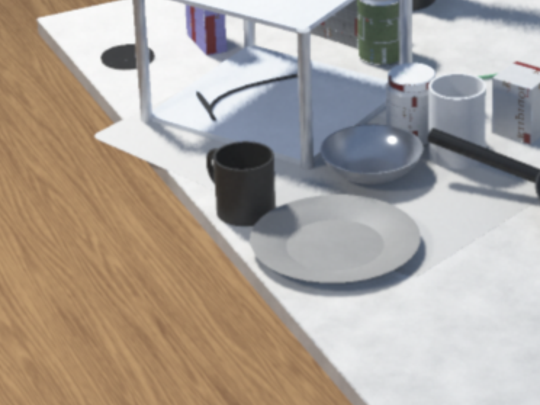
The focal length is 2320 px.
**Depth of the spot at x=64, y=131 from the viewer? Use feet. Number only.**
16.9

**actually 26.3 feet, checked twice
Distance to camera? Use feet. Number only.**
26.3

